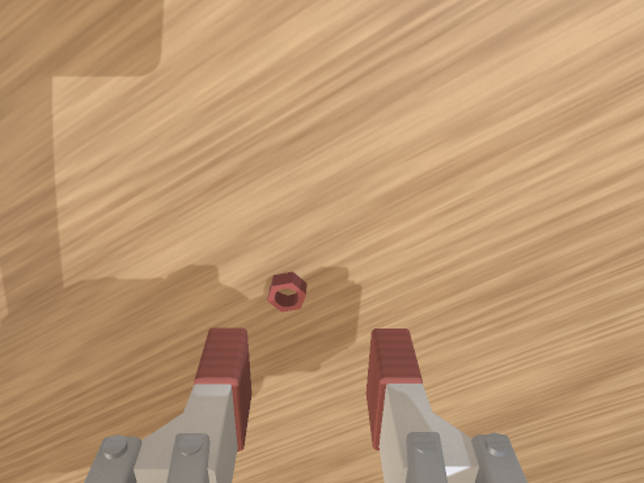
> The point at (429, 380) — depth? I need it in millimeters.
210
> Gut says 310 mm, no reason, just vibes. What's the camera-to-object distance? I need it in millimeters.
210
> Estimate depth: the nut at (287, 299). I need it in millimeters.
181
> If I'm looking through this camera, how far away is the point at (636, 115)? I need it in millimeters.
143
